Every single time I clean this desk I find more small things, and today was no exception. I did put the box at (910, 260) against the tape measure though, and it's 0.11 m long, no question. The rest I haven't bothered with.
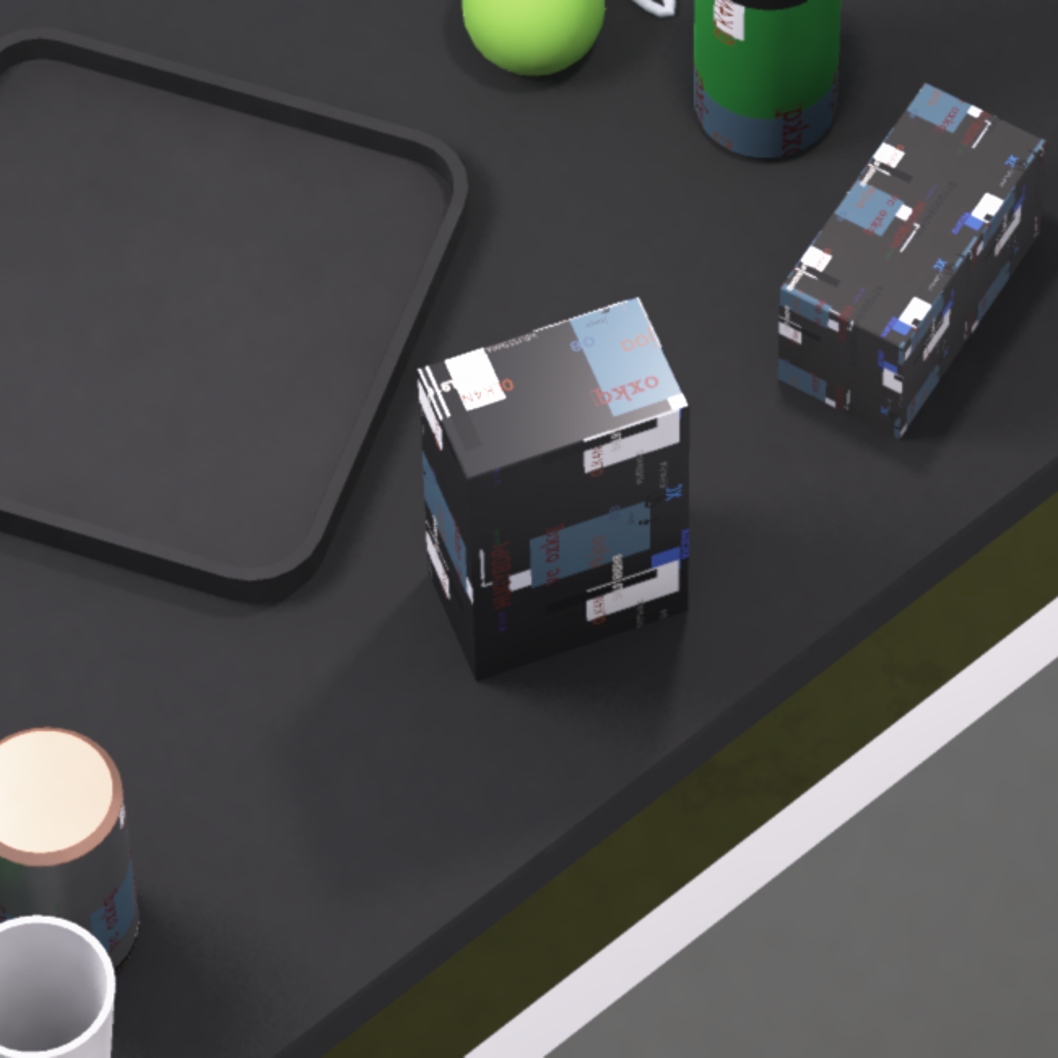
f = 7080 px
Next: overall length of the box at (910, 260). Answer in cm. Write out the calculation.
True size = 11.0 cm (your figure)
Answer: 11.0 cm
